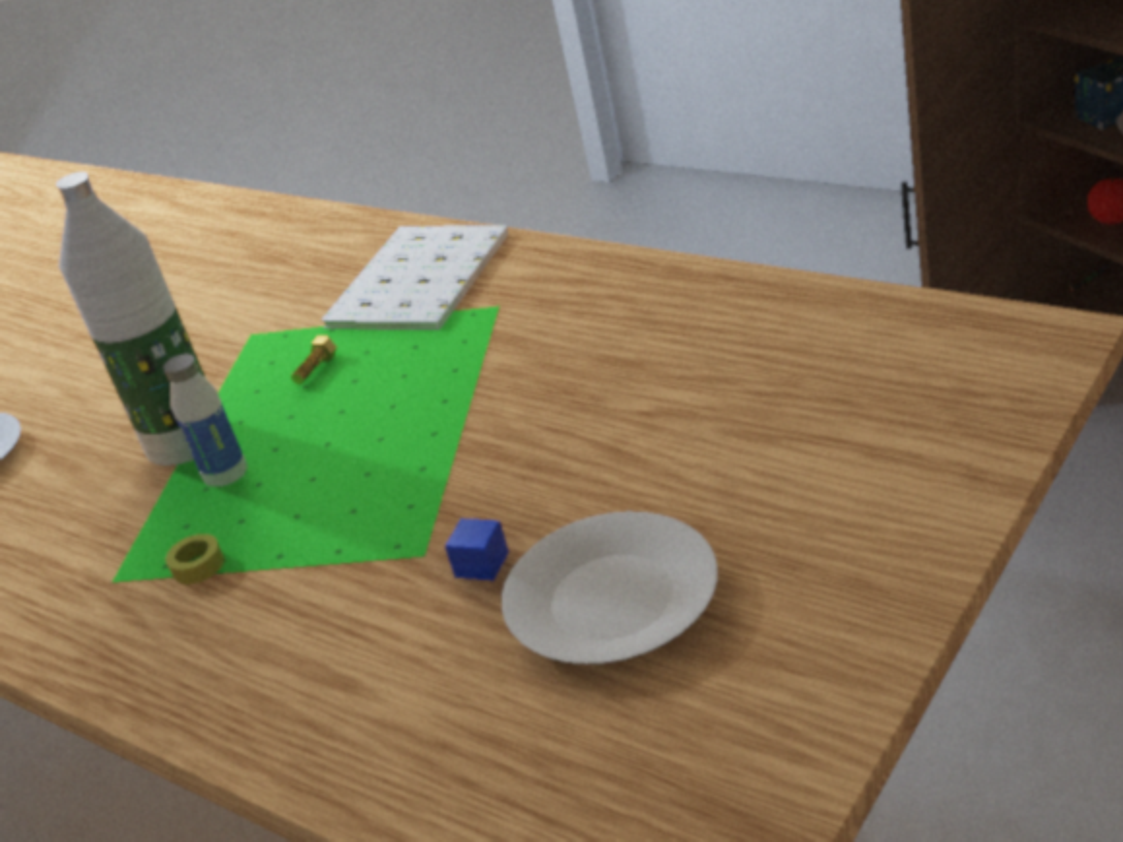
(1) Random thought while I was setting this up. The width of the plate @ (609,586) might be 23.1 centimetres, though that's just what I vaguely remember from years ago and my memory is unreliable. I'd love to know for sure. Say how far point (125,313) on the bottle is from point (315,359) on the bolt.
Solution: 24.5 centimetres.
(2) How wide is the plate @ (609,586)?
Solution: 18 centimetres.
